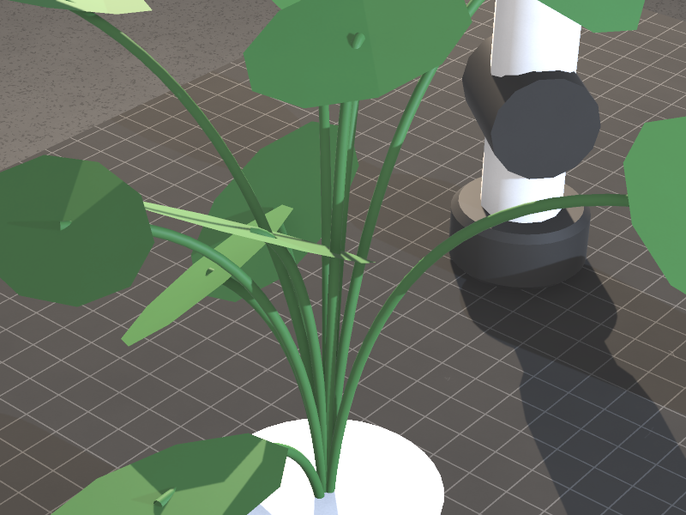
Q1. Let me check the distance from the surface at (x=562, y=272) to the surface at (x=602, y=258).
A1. 1.7 inches

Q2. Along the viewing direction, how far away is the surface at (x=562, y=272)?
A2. 37.2 inches

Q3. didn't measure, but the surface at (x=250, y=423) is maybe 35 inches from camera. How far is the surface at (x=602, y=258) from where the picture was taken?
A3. 38.5 inches

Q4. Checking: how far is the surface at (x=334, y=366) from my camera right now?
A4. 25.3 inches

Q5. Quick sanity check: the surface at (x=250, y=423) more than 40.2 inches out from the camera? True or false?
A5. false

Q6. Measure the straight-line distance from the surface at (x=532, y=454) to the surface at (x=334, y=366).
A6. 8.3 inches

